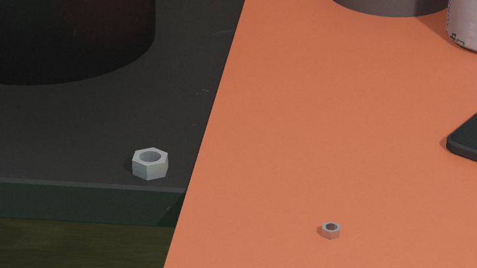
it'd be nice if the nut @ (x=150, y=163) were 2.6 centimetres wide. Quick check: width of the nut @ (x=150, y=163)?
~2 centimetres

